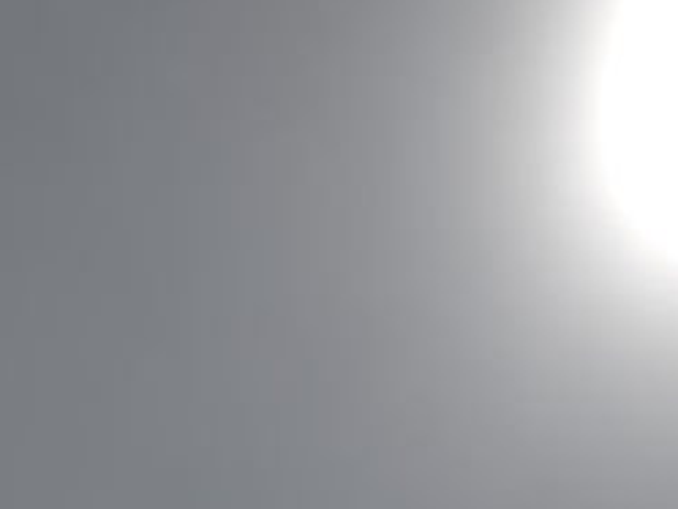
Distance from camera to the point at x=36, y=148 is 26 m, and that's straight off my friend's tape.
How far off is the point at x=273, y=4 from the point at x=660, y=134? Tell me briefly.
Around 13.5 cm, point to point.
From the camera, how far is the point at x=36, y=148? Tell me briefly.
26 m can't be right. It looks like about 25.5 cm.
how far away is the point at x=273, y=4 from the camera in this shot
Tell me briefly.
It's 27.4 cm away.
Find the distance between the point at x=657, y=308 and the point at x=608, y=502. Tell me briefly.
Roughly 5.8 cm.
